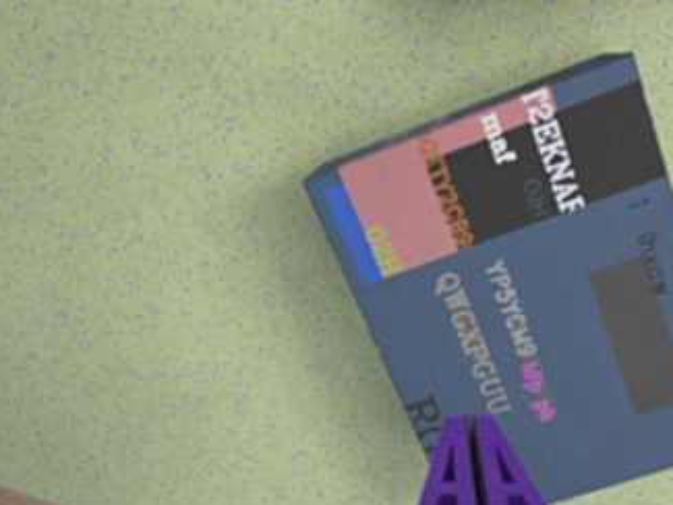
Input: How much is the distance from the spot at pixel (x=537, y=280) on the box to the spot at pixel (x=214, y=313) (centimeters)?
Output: About 13.7 cm.
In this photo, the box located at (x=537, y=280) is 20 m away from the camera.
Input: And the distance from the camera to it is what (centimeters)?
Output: About 19.7 cm, going by the photo. Is 20 m a typo?
